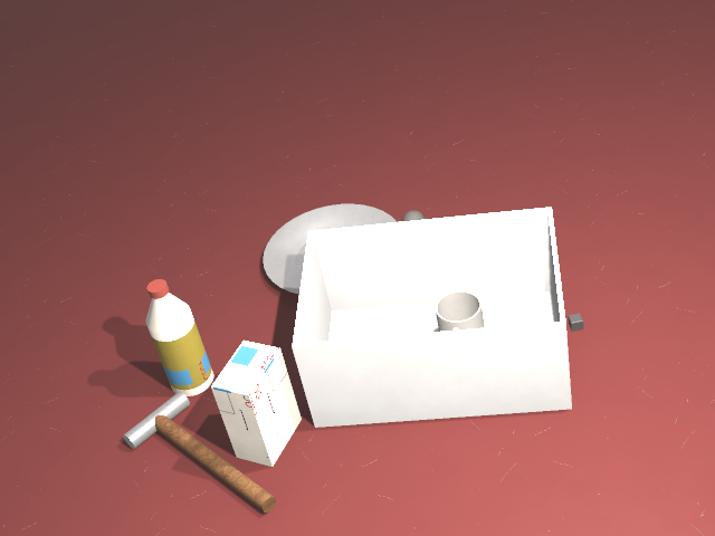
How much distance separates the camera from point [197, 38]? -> approximately 2.71 m
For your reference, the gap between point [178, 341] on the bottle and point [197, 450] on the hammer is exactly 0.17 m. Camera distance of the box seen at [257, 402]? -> approximately 1.59 m
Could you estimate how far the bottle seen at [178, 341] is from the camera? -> approximately 1.72 m
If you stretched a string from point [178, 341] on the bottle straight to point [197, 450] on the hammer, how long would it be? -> 0.17 m
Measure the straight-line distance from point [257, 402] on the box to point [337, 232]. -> approximately 0.33 m
